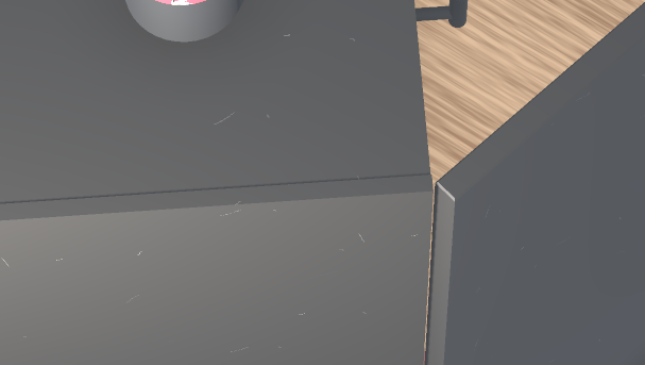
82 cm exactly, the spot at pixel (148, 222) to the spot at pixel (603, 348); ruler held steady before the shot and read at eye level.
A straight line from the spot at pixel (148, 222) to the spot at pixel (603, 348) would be 82 cm long.
